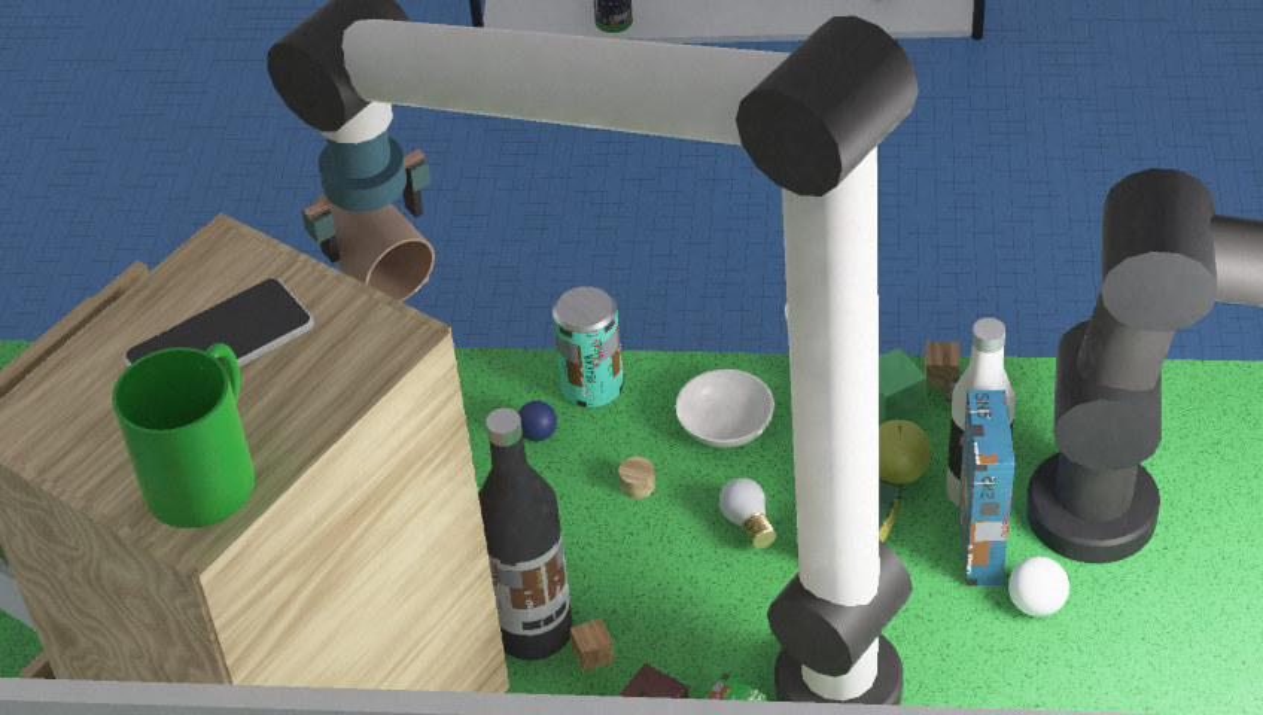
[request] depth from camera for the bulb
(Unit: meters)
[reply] 2.2
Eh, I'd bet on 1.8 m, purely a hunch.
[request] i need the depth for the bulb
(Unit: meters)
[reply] 2.2
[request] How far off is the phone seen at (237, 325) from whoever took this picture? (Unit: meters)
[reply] 1.8
